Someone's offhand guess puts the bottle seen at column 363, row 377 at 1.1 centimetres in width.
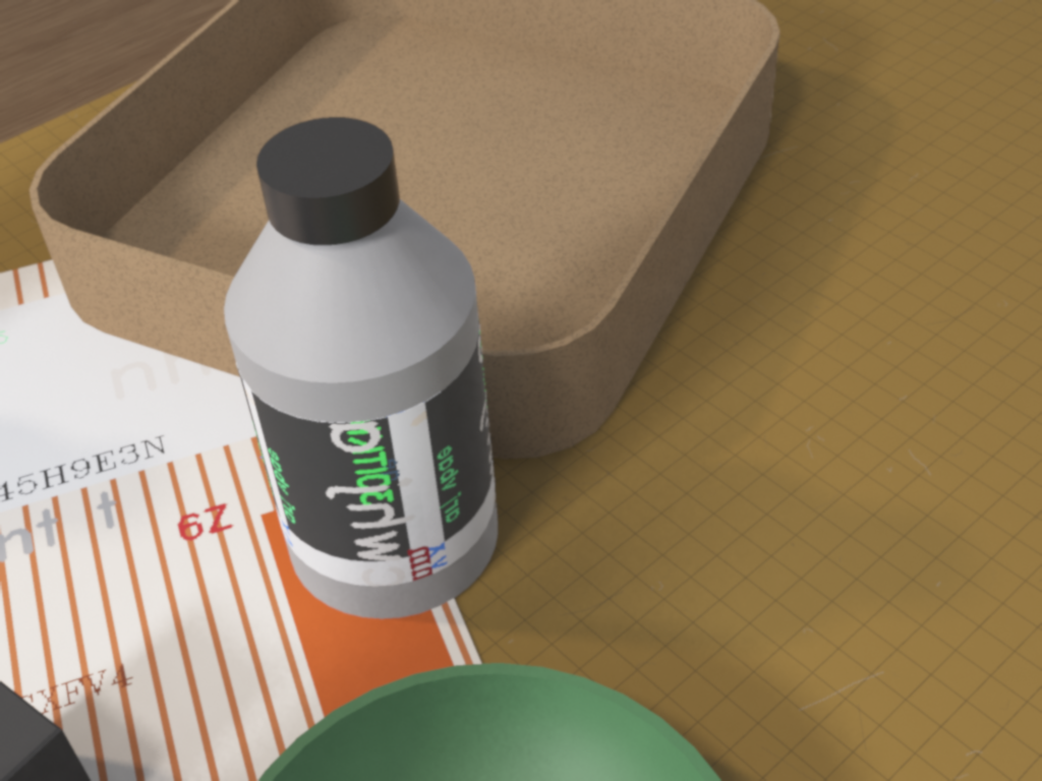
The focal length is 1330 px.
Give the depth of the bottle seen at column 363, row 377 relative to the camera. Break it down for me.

True span: about 5.8 cm
Edge pixels: (245, 398), (479, 336)
Span in pixels = sqrt((479 - 245)^2 + (398 - 336)^2) = 242 px
Distance = focal length * true span / span in pixels = 1330 * 5.8 / 242 = 31.9 cm
